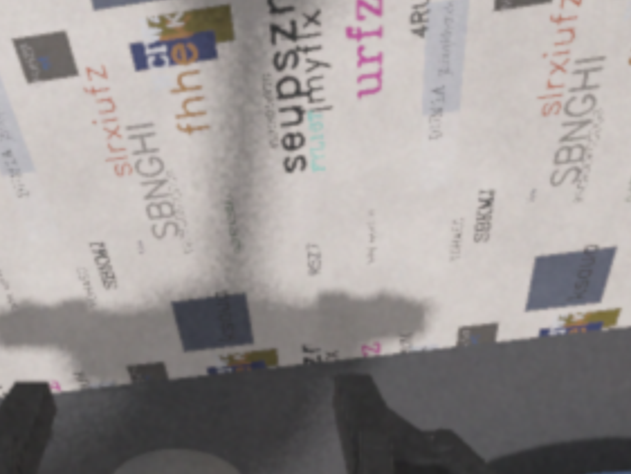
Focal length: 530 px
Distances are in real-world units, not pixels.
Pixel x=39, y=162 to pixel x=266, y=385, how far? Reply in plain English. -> Around 11.9 cm, point to point.
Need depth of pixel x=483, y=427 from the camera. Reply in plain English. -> Around 24.1 cm.
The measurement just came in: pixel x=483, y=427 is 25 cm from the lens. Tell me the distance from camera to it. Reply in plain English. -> That's given as 25 cm.
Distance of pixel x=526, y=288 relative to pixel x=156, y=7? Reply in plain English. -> It comes to 15.6 cm.
